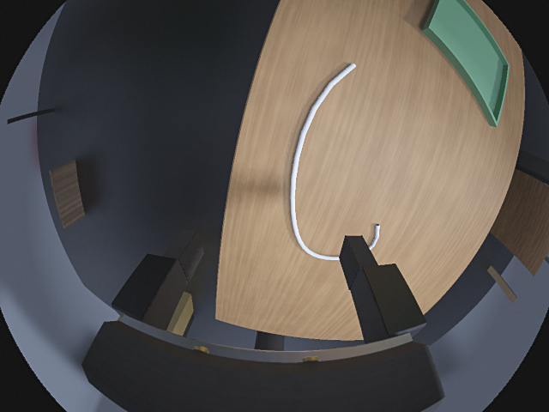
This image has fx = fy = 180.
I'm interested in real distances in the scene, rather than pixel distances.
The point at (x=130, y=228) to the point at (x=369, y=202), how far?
Just about 1847 mm.
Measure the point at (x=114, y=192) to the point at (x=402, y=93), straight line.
Somewhere around 1872 mm.
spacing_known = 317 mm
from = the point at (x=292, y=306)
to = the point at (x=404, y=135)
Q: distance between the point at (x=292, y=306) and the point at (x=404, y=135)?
No need to estimate: it's 317 mm.
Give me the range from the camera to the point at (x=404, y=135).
The depth is 159 mm.
